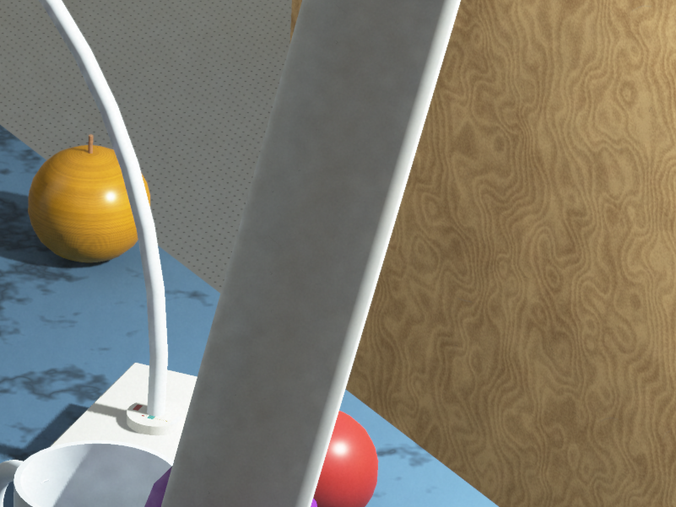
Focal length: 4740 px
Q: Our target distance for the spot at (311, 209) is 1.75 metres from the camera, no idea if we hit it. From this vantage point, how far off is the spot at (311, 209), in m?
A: 1.88 metres
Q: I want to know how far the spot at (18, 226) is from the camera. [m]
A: 2.59 metres
